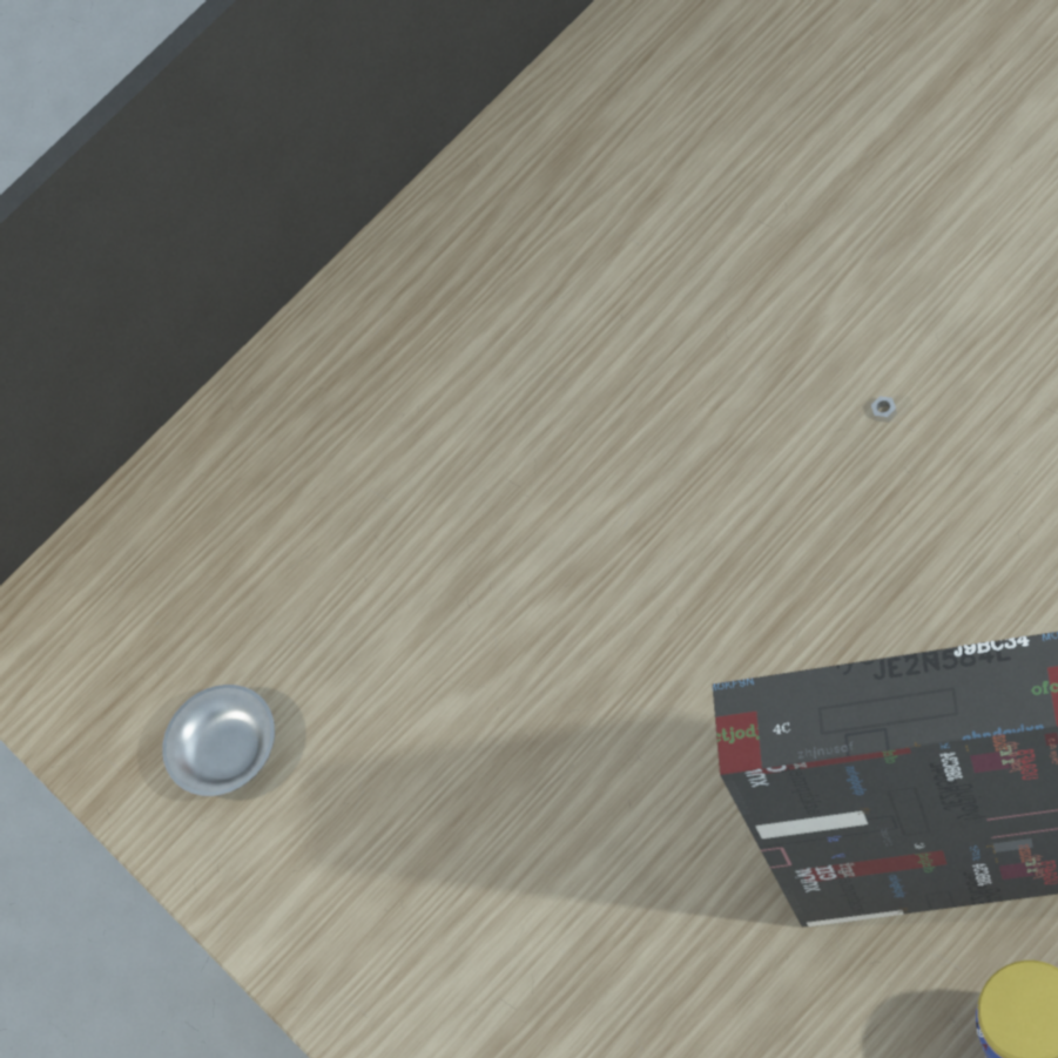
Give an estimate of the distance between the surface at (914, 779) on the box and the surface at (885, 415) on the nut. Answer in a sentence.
My estimate is 0.43 m.
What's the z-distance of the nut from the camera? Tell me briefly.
Approximately 1.6 m.
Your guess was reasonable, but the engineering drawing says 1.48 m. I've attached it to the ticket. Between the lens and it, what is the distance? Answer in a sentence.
The stated value is 1.48 m.
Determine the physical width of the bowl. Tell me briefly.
0.08 m
